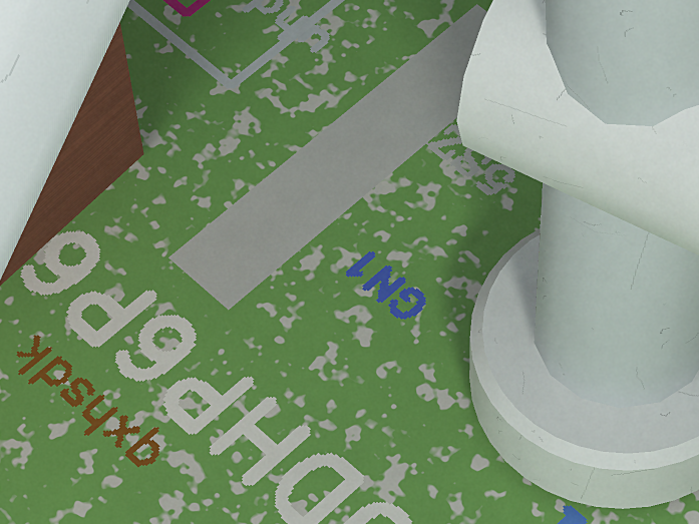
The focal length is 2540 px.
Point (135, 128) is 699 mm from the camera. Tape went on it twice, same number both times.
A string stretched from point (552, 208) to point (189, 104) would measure 169 mm.
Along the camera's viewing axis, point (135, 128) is 699 mm out.
